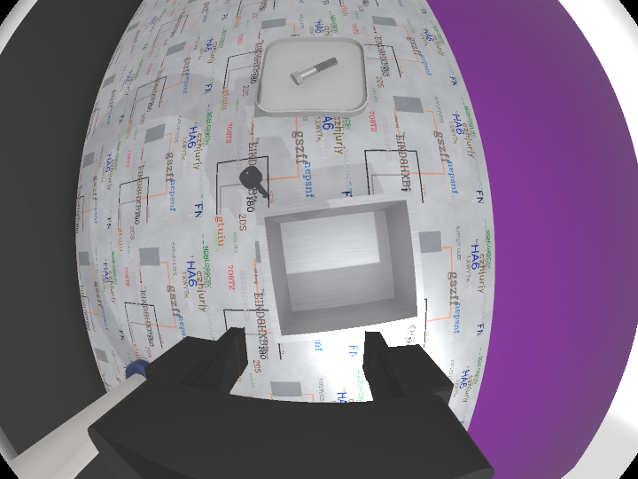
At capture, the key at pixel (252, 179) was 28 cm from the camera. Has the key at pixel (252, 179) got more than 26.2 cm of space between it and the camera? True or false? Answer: true
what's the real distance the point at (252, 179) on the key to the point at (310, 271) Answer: I get 13.2 cm.
